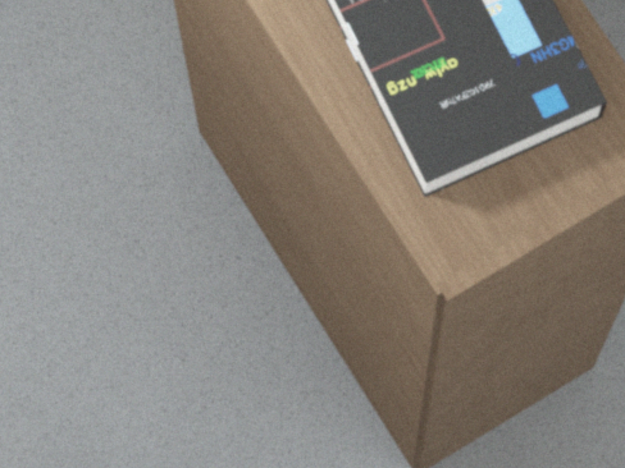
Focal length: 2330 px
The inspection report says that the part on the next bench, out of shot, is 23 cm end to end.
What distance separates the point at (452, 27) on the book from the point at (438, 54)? ~2 cm
